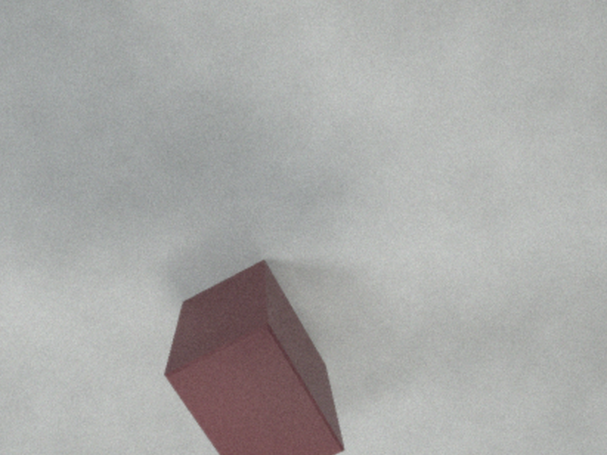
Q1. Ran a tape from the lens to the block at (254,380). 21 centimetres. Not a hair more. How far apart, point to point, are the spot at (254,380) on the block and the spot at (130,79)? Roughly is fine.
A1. Roughly 12 centimetres.

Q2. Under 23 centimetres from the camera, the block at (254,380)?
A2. Yes.

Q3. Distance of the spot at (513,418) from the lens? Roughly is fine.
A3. Roughly 30 centimetres.

